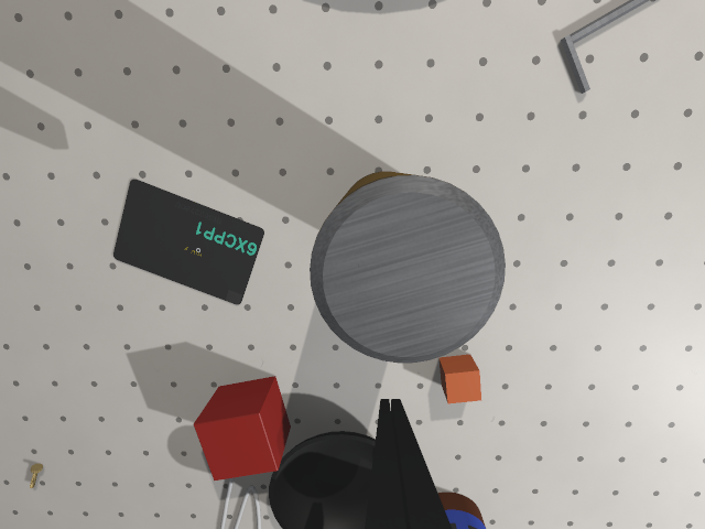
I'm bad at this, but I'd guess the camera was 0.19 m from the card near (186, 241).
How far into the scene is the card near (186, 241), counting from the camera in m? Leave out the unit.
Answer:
0.236
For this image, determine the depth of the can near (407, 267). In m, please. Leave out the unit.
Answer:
0.098
